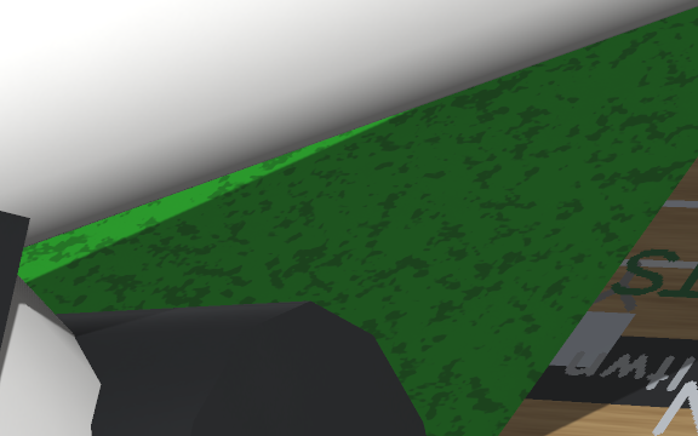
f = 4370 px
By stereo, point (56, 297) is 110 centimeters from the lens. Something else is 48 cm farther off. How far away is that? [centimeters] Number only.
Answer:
158
